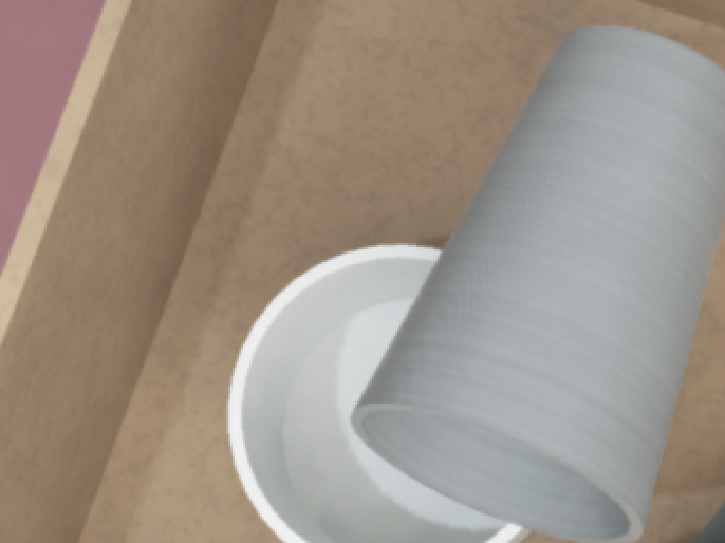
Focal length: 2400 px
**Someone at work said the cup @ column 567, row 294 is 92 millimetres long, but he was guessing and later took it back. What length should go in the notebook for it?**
125 millimetres.

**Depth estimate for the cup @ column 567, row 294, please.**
546 millimetres.

